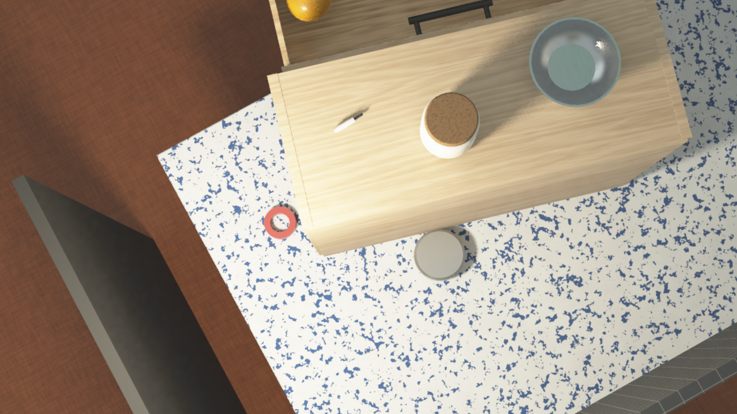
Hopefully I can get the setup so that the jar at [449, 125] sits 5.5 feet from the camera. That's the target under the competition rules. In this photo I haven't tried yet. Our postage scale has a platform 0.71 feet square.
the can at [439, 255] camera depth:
6.9 feet.
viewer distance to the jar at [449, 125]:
5.3 feet.
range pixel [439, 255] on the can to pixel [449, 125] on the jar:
1.8 feet.
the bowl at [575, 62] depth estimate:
5.6 feet.
